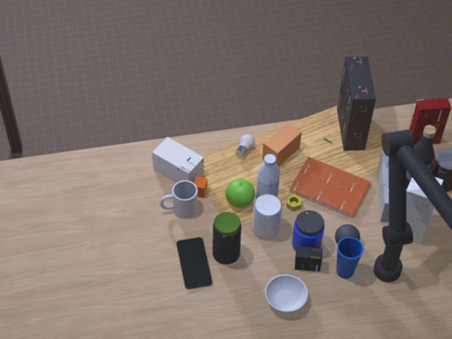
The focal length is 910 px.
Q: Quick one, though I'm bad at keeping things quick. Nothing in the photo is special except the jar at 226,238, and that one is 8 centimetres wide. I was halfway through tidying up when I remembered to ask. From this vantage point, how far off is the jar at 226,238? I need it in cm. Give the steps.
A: Actual size ≈ 8.0 cm, as given
Endpoints: (212, 238), (240, 238)
Size in pixels = 240 - 212 = 28 px
Distance = focal length * actual size / size in pixels = 910 * 8.0 / 28 = 260.0 cm
